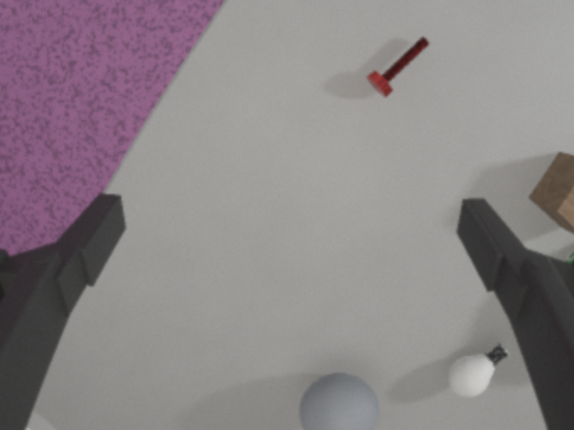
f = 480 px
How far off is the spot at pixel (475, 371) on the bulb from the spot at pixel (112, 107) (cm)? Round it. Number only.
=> 94
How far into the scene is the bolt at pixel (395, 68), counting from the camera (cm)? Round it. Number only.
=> 23
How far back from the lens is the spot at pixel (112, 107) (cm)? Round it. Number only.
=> 99
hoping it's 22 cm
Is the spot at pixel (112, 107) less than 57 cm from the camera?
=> No
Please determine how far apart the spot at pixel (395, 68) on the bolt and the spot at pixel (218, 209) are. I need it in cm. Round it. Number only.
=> 12
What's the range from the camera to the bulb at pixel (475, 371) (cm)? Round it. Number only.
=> 26
